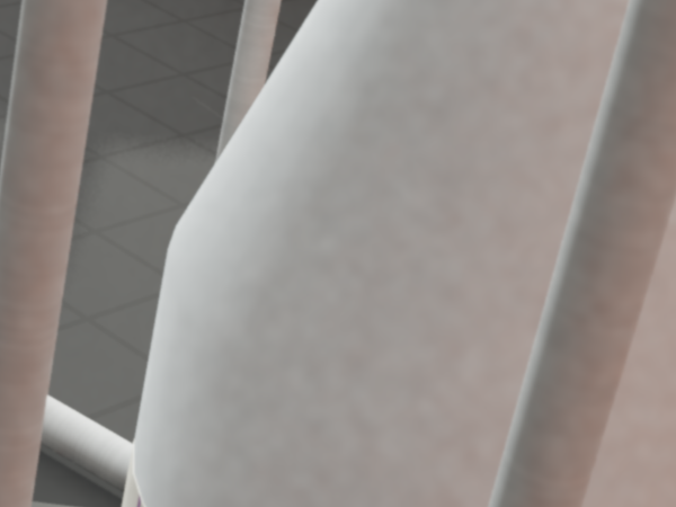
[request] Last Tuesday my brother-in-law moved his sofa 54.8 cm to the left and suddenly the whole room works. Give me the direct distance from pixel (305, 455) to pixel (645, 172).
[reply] approximately 6.4 cm
